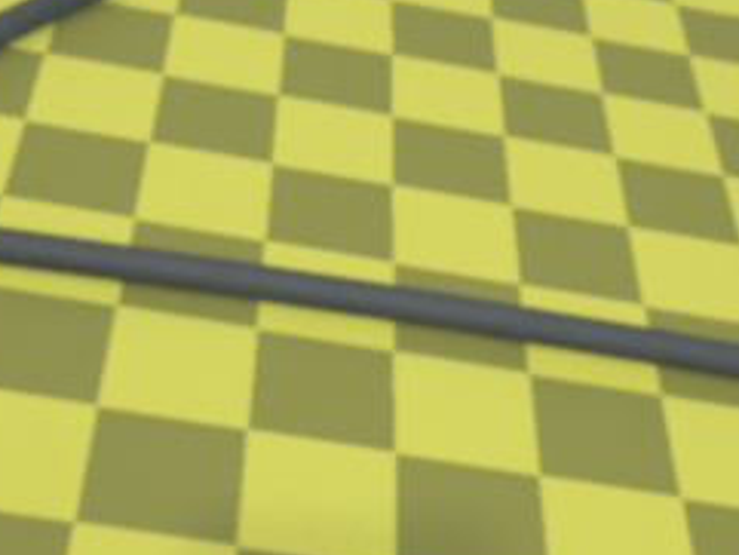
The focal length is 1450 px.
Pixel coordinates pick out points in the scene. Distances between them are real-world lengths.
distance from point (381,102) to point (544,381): 0.066 m
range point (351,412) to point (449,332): 0.023 m
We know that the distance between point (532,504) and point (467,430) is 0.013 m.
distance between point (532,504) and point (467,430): 0.013 m
